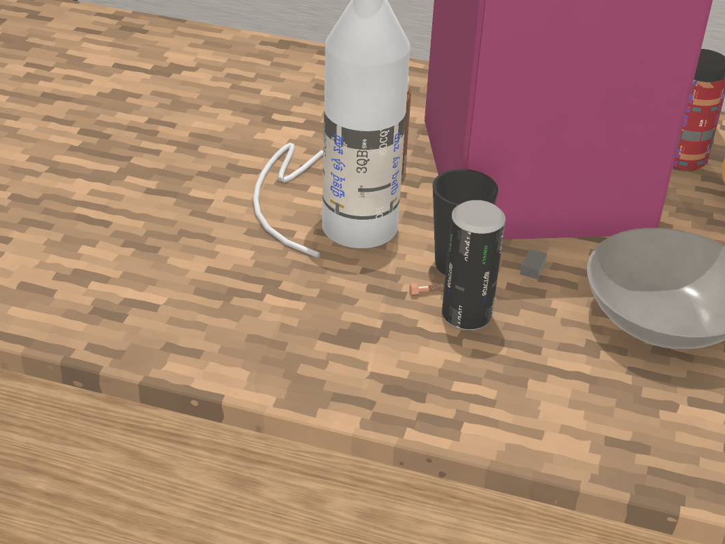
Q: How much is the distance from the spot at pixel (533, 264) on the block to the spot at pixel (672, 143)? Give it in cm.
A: 19.9
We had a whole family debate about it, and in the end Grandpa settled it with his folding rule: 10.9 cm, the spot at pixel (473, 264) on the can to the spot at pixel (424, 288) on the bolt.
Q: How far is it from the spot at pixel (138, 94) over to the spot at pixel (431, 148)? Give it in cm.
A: 40.4
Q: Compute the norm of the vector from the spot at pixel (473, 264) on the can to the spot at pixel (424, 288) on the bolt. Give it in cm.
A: 10.9
